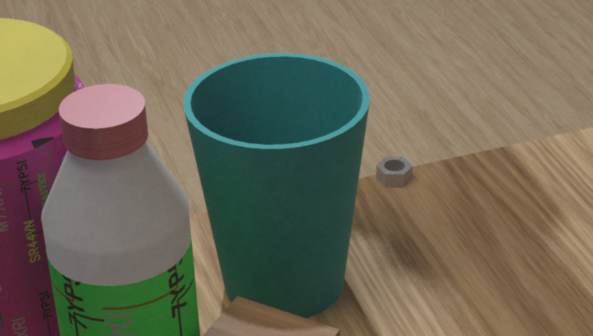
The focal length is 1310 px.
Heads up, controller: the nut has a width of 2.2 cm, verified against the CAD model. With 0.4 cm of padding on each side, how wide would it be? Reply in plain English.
It works out to 3 cm.
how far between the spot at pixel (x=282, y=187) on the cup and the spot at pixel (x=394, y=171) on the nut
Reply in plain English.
The straight-line distance between the spot at pixel (x=282, y=187) on the cup and the spot at pixel (x=394, y=171) on the nut is 17.5 cm.
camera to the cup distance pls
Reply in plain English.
The range from the camera to the cup is 64.8 cm.
